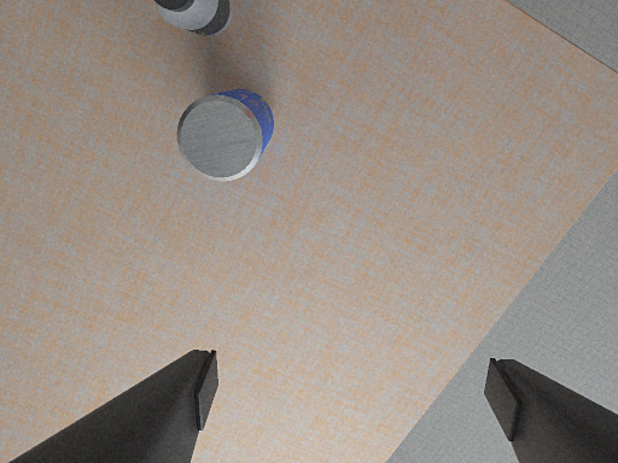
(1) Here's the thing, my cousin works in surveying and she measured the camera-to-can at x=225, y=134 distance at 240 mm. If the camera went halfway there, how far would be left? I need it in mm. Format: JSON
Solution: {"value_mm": 120}
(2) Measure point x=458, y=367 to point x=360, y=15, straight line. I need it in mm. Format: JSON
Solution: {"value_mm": 312}
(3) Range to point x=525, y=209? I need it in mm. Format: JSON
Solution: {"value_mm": 348}
